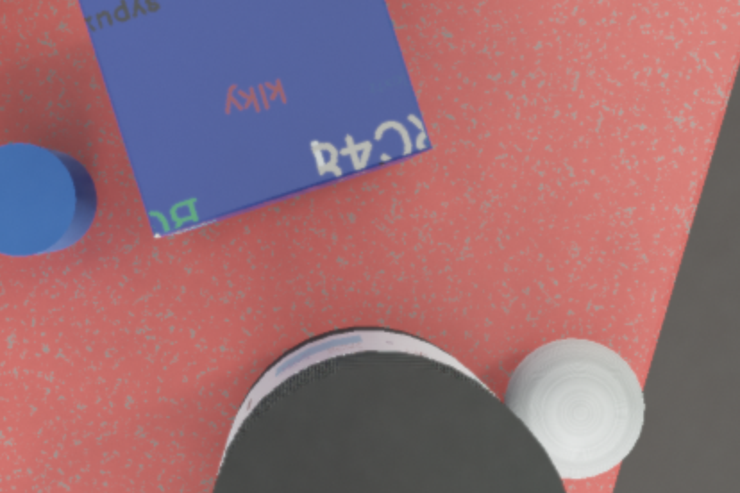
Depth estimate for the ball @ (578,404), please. I'd estimate 85.1 cm.
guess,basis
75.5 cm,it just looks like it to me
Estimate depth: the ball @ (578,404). Roughly 85.1 cm from the viewpoint.
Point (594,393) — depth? That's 85.3 cm.
